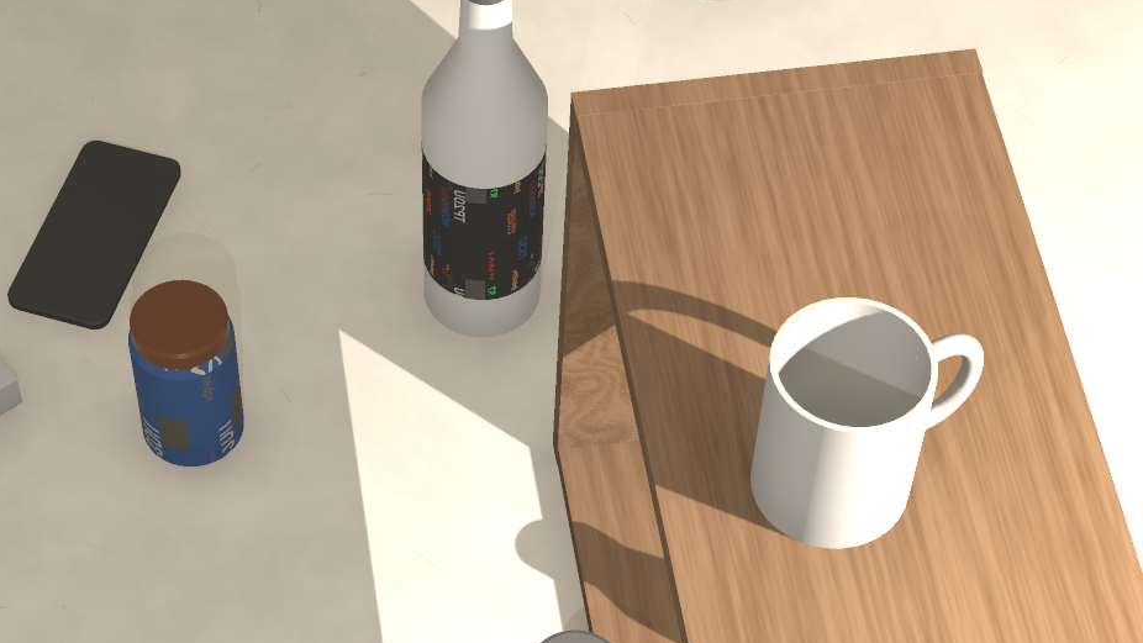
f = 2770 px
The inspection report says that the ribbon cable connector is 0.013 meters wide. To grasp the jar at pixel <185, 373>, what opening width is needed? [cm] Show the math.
Distance ≈ 167.4 cm
Endpoints: (135, 380), (237, 365)
Size in pixels = √((237 − 135)² + (380 − 365)²) = 103 px
Physical size = distance × size in pixels ÷ focal length = 167.4 × 103 ÷ 2770 = 6.2 cm
